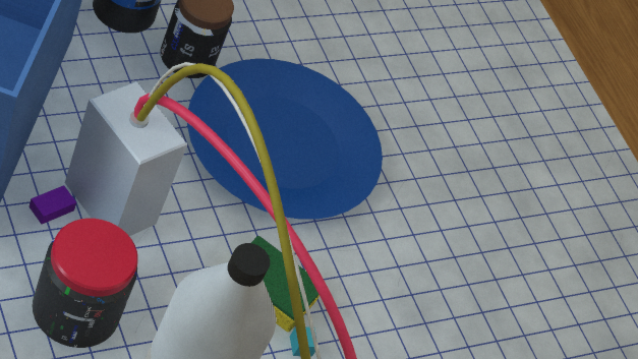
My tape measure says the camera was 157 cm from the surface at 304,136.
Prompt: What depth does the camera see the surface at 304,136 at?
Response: 157 cm.

